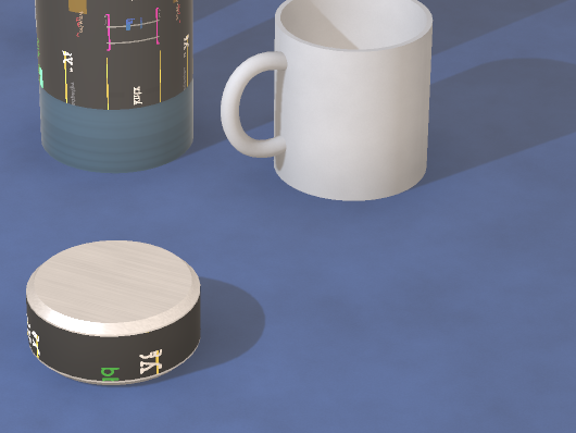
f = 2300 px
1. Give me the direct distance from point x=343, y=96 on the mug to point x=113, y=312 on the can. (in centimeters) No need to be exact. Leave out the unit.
21
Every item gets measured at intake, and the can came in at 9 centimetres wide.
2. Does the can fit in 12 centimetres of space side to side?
yes
